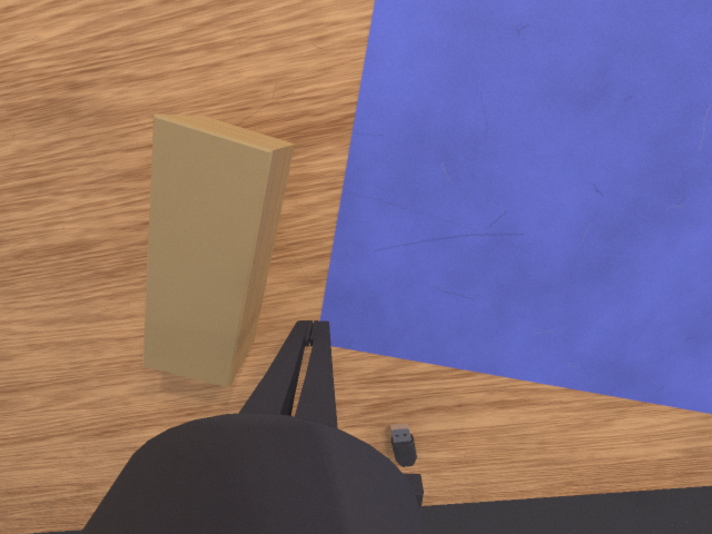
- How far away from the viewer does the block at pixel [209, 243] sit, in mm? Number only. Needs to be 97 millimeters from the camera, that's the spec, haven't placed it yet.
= 137
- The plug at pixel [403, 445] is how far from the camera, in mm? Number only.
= 224
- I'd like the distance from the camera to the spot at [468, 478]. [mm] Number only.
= 250
